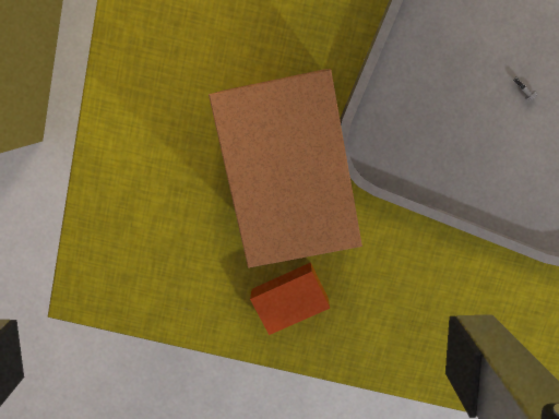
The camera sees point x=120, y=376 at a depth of 55 inches.
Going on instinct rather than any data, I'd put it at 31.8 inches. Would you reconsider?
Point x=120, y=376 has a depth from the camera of 55 inches.
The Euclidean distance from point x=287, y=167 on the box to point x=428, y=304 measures 8.4 inches.
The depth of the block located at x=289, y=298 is 19 inches.
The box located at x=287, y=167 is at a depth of 15.1 inches.
